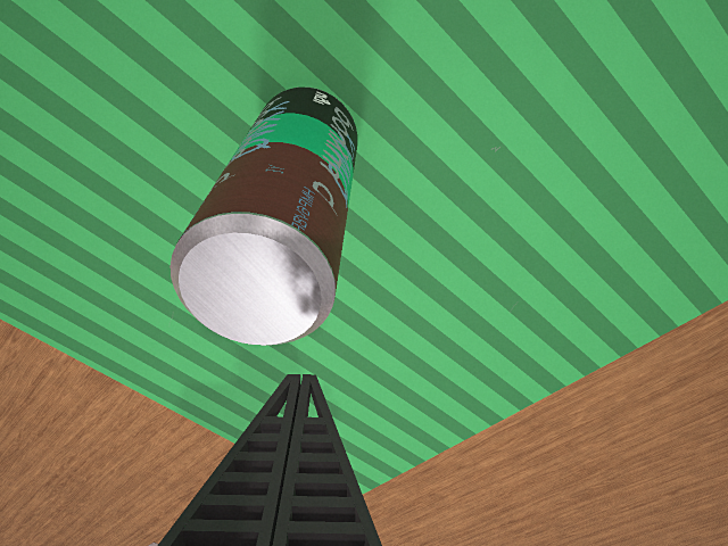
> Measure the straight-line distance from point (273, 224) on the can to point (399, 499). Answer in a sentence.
I get 83.6 inches.
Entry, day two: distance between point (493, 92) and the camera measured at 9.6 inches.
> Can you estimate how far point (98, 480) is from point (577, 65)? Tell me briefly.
94.4 inches
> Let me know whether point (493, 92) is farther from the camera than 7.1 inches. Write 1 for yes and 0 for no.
1
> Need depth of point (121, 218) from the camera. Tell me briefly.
Depth: 11.7 inches.
